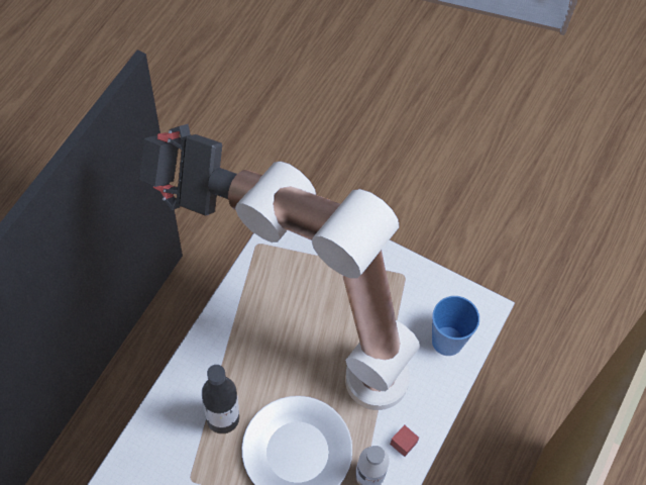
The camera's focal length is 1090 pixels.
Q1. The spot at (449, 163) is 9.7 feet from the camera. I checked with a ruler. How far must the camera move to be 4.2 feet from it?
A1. 5.5 feet.

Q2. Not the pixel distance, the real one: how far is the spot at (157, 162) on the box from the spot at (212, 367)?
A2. Roughly 1.2 feet.

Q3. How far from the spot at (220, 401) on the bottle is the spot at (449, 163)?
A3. Roughly 4.4 feet.

